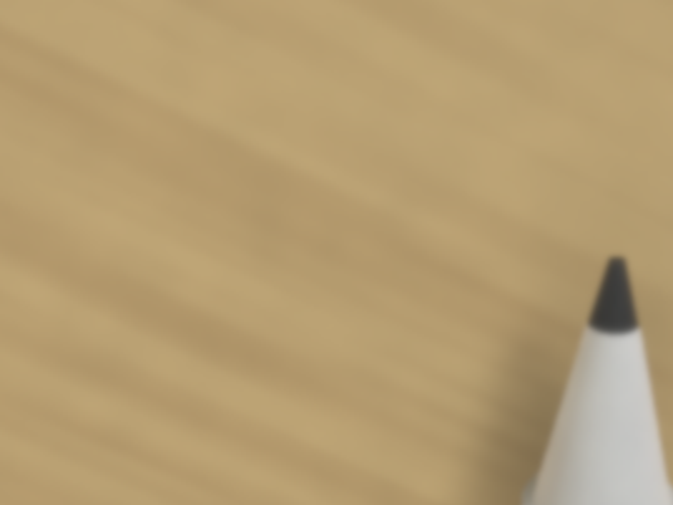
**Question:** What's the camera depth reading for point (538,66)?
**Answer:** Around 11.3 centimeters.

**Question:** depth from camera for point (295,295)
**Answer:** Around 12.4 centimeters.

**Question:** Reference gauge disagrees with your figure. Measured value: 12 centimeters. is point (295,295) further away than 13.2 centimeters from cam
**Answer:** No.

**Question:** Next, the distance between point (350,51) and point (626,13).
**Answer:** Around 2.6 centimeters.

